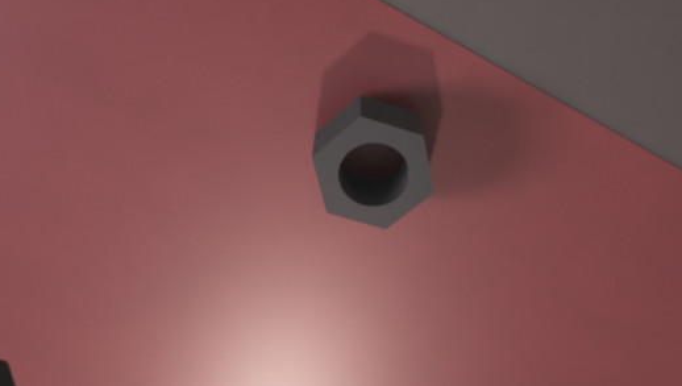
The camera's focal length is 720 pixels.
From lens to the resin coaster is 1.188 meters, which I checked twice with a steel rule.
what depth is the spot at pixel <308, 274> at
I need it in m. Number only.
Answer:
0.244
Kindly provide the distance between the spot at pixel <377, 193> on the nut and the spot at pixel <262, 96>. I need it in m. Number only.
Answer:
0.044
